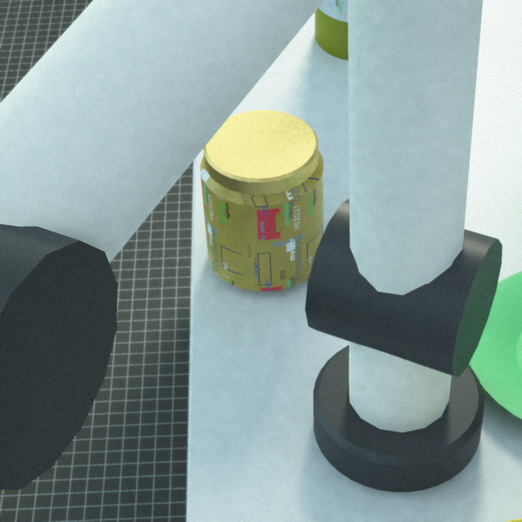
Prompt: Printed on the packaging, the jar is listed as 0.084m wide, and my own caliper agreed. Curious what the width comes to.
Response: You said it's 0.084m.

